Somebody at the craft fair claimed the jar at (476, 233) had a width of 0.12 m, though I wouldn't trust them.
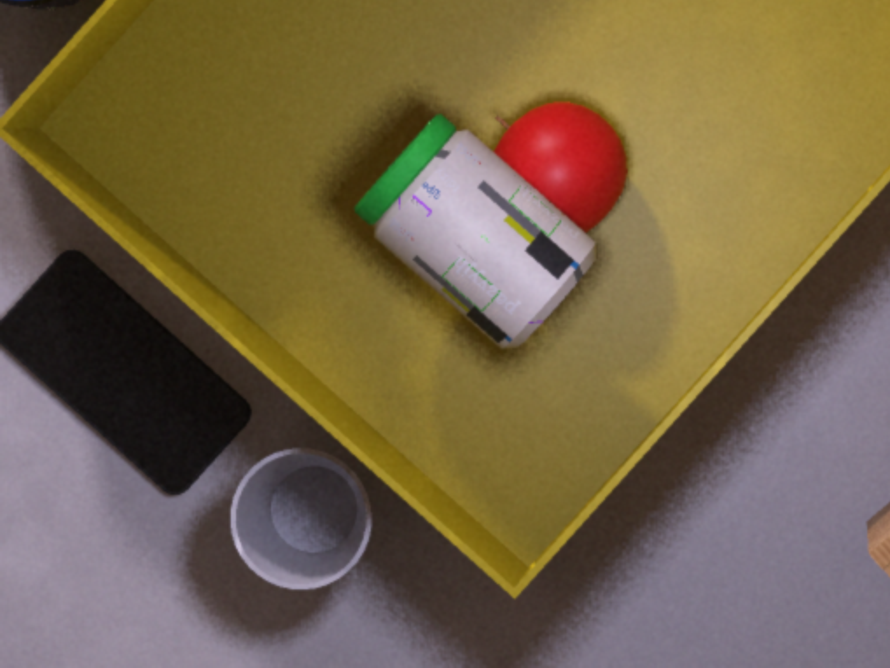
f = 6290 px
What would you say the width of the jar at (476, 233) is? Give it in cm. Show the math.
Distance ~ 361.3 cm
Edges: (430, 284), (523, 179)
Span in the image = sqrt((523 - 430)**2 + (284 - 179)**2) = 140 px
True span = distance * span in the image / focal length = 361.3 * 140 / 6290 = 8.0 cm
